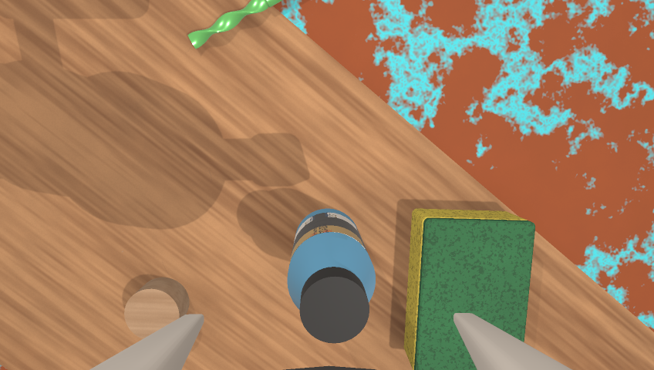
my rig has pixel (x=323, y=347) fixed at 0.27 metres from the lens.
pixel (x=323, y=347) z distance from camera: 0.27 metres
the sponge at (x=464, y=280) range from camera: 0.231 metres
